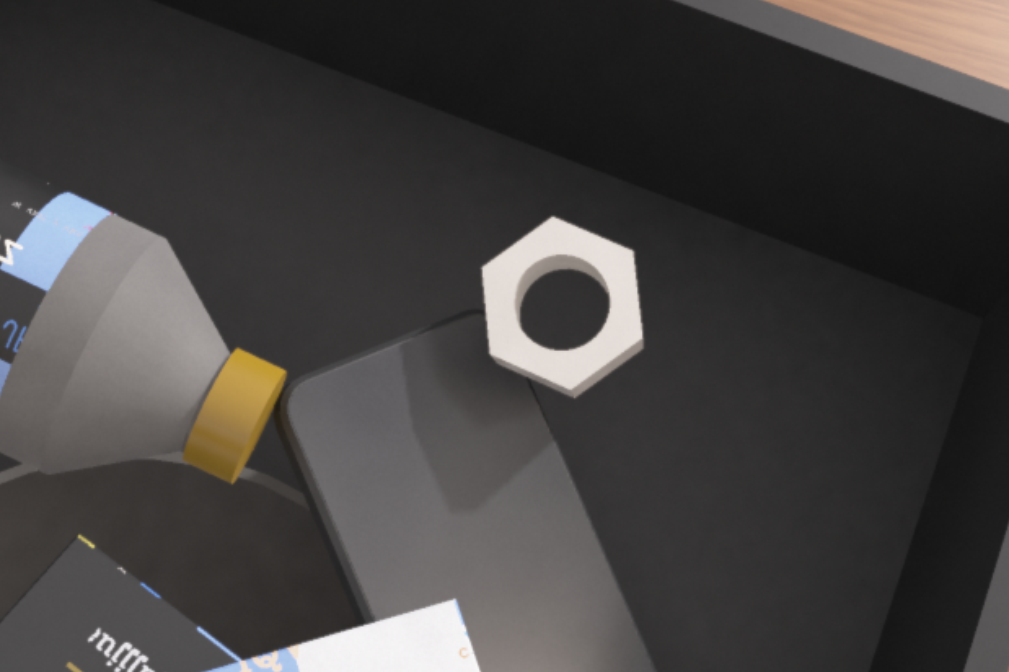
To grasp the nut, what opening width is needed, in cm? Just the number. 3.9
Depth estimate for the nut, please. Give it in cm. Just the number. 42.7
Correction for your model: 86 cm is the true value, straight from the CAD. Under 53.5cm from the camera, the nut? No.
